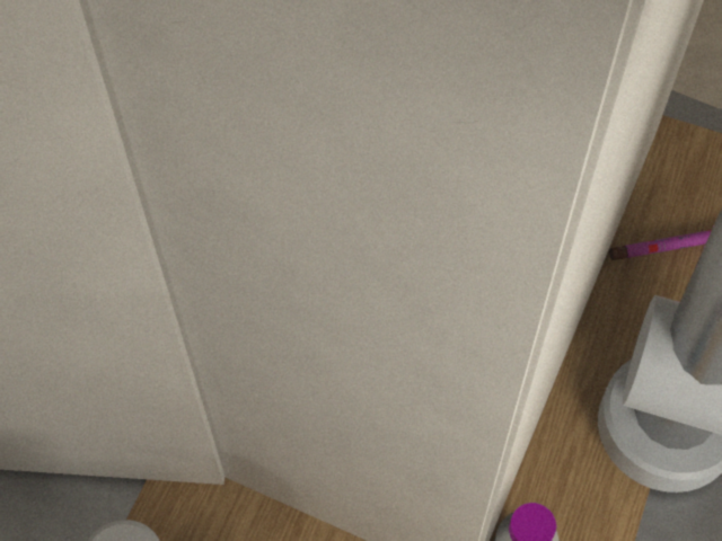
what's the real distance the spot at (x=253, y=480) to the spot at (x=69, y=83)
46.1 cm
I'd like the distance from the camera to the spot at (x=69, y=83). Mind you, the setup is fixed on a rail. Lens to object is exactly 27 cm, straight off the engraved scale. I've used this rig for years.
27 cm
